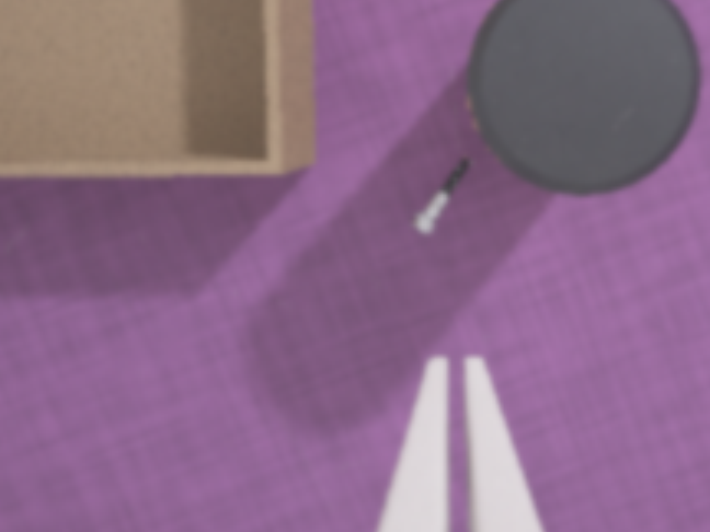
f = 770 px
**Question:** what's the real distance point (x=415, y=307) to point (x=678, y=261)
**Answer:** 11.7 centimetres.

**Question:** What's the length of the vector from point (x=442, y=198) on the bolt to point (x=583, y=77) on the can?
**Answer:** 13.1 centimetres.

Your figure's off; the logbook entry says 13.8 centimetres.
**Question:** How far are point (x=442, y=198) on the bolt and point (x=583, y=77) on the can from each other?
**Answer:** 13.8 centimetres.

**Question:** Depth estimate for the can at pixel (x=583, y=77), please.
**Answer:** 21.1 centimetres.

